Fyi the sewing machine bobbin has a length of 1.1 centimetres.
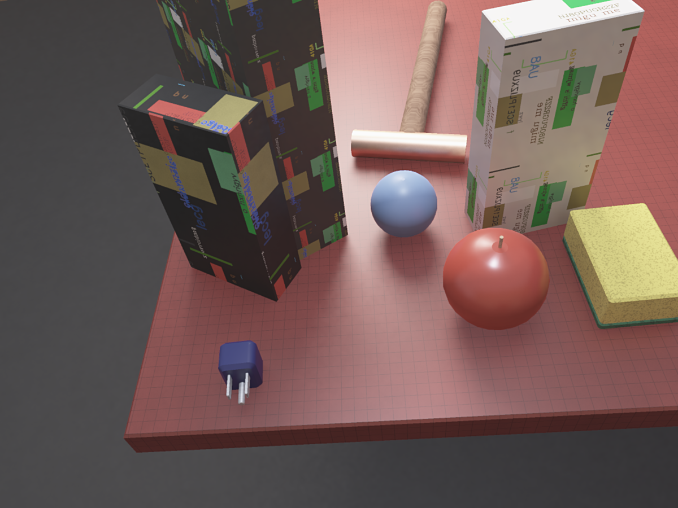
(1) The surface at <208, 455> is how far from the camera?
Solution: 133.4 centimetres
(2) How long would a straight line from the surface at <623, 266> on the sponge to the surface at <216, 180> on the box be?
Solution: 29.5 centimetres
